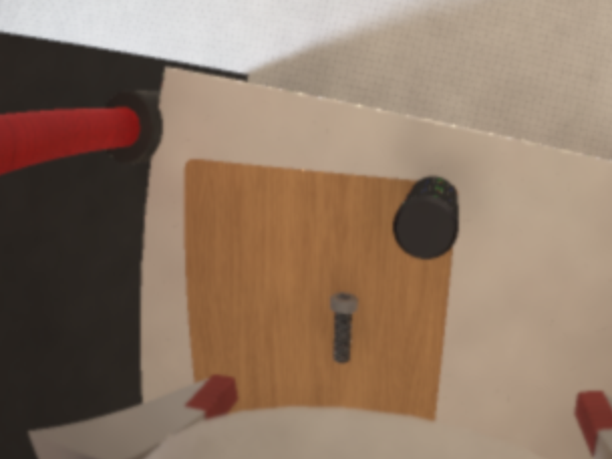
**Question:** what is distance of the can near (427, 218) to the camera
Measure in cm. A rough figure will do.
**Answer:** about 38 centimeters

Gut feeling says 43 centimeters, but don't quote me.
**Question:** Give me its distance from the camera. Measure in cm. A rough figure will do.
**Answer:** about 38 centimeters

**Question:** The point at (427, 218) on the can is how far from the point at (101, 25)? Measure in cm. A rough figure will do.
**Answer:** about 147 centimeters

